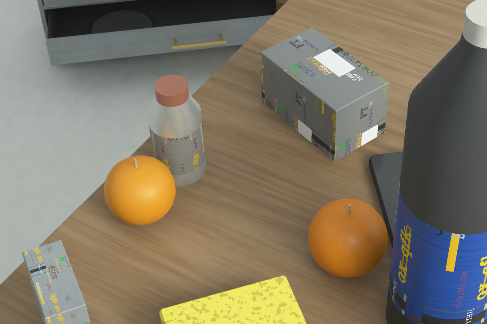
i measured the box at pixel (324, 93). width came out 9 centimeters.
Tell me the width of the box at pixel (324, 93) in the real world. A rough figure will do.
9 centimeters.
